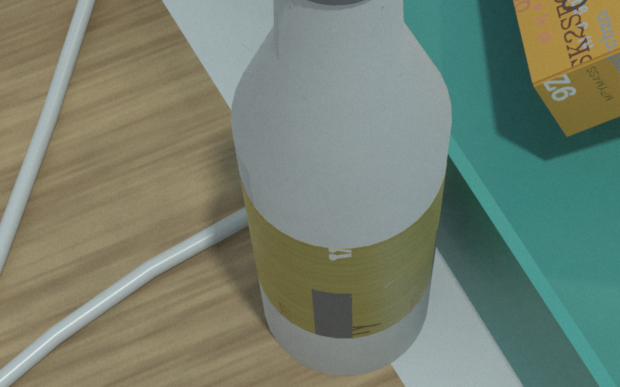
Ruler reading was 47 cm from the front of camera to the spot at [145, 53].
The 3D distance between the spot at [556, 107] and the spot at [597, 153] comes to 5 cm.
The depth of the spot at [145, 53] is 47 cm.
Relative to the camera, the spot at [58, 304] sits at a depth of 43 cm.
